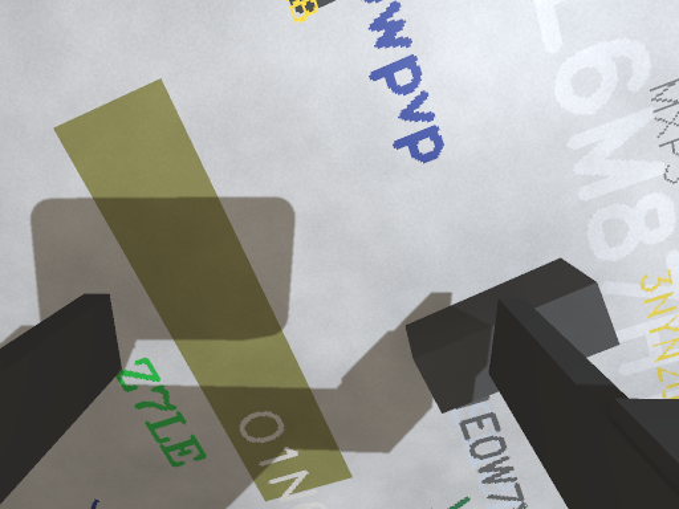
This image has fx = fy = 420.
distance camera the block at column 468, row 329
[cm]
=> 13.4 cm
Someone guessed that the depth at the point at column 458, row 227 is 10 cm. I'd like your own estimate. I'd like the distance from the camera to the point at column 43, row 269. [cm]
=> 15.5 cm
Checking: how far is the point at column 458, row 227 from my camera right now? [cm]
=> 14.4 cm
